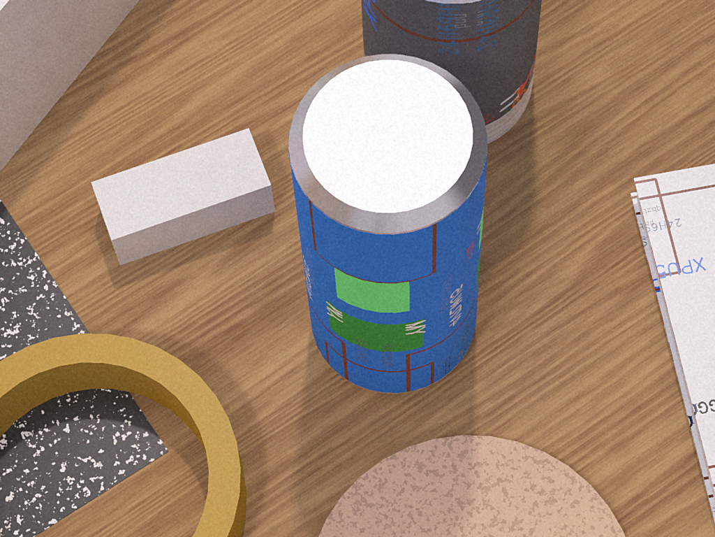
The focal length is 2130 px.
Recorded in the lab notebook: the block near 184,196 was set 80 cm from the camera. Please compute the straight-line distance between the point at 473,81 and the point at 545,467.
The direct distance between the point at 473,81 and the point at 545,467 works out to 14.3 cm.
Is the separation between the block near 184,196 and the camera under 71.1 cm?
nope
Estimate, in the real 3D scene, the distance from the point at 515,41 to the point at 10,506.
A straight line from the point at 515,41 to the point at 10,506 would be 25 cm long.
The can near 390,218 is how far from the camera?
The can near 390,218 sits 65 cm from the camera.
